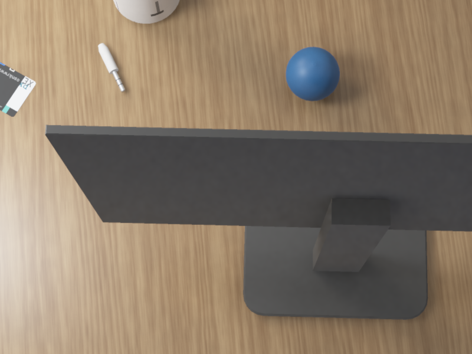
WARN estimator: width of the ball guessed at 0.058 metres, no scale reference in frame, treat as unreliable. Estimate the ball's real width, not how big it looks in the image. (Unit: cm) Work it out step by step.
Distance ≈ 121.5 cm
Opposite edges: (293, 93), (331, 55)
Apparent size = √((331 − 293)² + (93 − 55)²) = 54 px
Focal length ≈ 1000 px
Real size = distance × apparent size ÷ focal length = 121.5 × 54 ÷ 1000 = 6.6 cm
